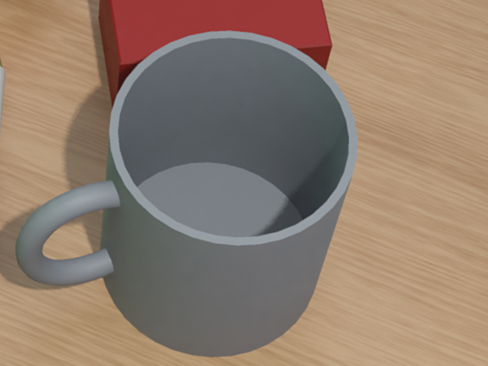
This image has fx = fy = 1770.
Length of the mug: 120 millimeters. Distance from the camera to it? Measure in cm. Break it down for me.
True size = 12.0 cm (as stated)
Edges: (134, 326), (278, 41)
Apparent size = sqrt((278 - 134)^2 + (326 - 41)^2) = 319 px
Depth = focal length * true size / apparent size = 1770 * 12.0 / 319 = 66.6 cm
